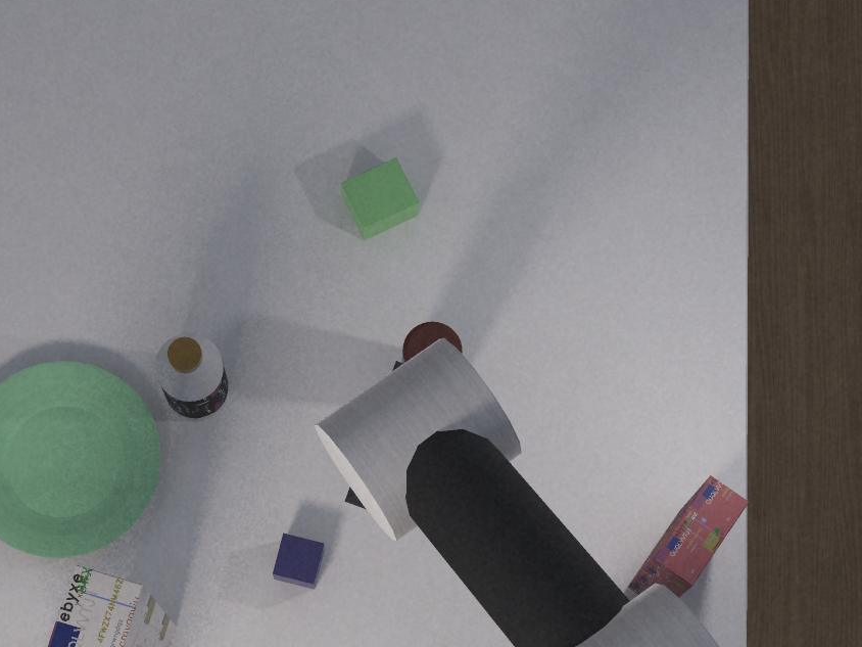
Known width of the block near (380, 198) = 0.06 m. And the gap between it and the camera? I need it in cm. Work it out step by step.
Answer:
True size = 6.0 cm (as stated)
Edges: (350, 212), (409, 185)
Size in pixels = √((409 − 350)² + (212 − 185)²) = 65 px
Focal length ≈ 2180 px
Distance from the camera = focal length × true size ÷ size in pixels = 2180 × 6.0 ÷ 65 = 201.2 cm
